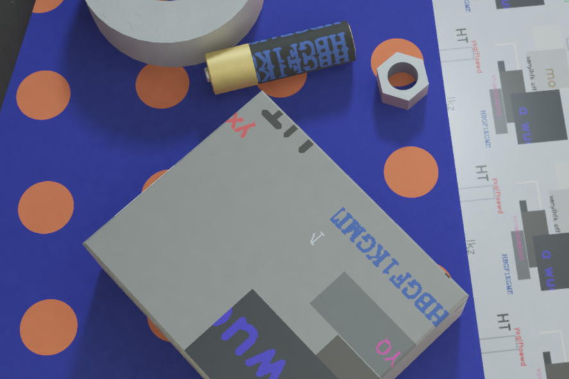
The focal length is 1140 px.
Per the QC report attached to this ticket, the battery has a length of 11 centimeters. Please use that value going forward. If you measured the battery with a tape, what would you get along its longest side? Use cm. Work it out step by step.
Real size ≈ 11.0 cm (given)
There's nothing to calculate: the length is 11.0 cm.
